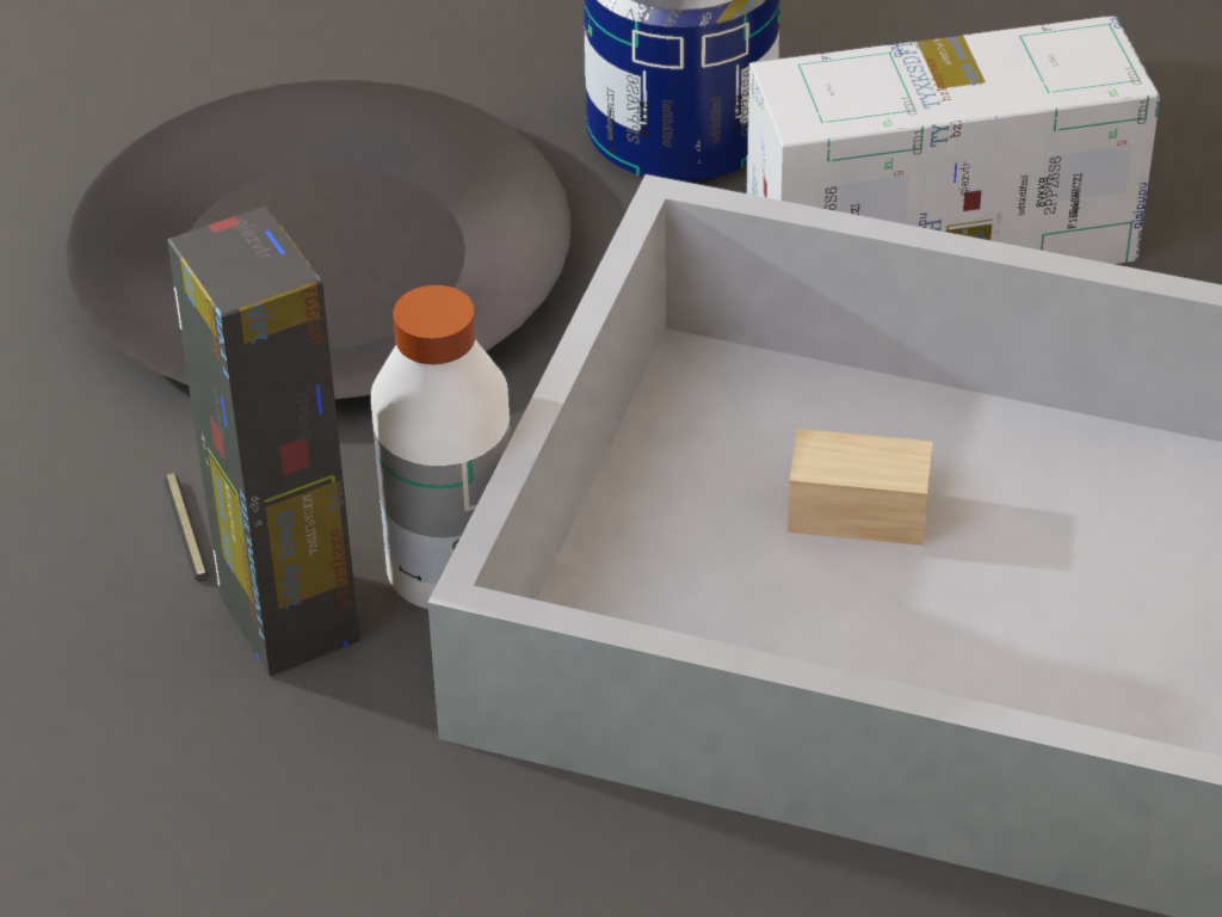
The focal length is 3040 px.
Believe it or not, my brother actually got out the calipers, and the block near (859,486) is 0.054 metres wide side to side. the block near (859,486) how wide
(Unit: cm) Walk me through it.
Actual size ≈ 5.4 cm (as stated)
Answer: 5.4 cm
